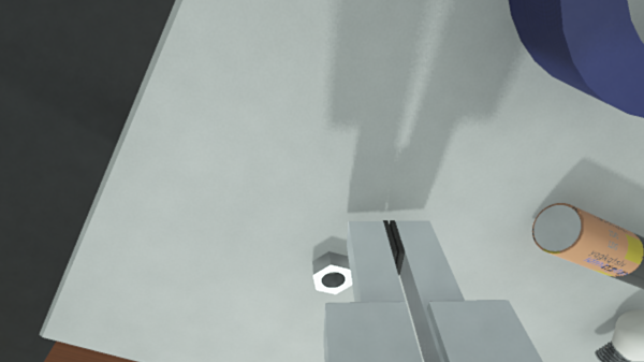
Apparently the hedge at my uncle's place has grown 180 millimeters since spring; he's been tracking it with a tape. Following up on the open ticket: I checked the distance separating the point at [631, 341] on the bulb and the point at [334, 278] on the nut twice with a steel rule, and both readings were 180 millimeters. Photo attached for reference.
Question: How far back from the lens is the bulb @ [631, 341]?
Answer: Around 207 millimeters.

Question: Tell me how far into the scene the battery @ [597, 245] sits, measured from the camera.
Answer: Around 152 millimeters.

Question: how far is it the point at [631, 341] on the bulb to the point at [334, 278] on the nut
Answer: 180 millimeters.

